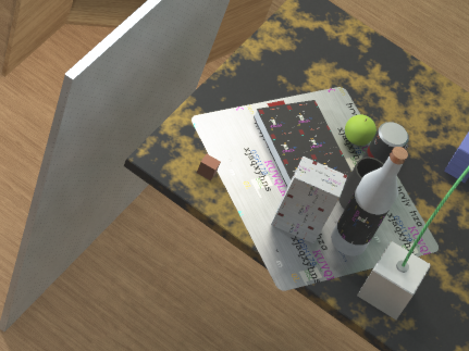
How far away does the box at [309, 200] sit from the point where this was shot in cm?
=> 280 cm
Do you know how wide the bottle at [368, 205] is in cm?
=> 7 cm
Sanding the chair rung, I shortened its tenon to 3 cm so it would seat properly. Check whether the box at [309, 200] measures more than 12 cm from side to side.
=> no
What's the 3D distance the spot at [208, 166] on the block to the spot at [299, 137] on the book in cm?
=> 24 cm
